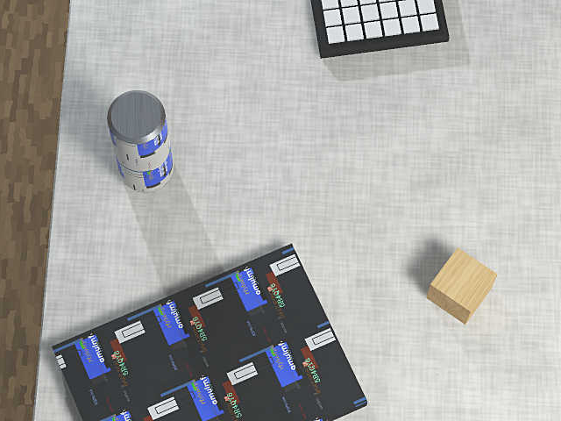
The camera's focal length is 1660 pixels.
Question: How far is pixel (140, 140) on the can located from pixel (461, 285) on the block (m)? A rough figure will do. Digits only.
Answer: 0.3

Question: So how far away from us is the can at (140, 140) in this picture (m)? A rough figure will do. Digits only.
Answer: 1.5

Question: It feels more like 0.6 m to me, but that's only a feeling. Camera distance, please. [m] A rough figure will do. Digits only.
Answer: 1.5

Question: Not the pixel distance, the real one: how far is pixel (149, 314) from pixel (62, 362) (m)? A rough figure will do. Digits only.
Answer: 0.1

